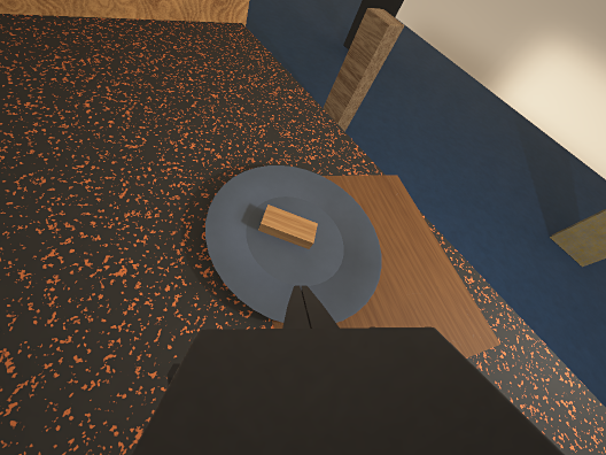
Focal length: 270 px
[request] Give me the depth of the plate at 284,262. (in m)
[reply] around 0.385 m
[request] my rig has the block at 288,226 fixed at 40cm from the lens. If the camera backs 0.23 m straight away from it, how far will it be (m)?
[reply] 0.63 m
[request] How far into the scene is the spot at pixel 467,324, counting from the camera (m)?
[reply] around 0.446 m
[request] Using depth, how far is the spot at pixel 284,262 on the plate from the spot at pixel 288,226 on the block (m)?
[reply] around 0.052 m
